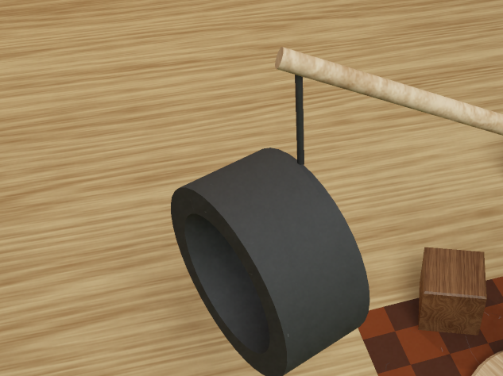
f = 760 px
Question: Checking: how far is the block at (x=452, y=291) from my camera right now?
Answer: 58.3 cm.

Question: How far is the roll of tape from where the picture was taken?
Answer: 32.7 cm.

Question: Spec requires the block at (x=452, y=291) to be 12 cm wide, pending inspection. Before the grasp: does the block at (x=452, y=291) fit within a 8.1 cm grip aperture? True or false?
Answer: True.

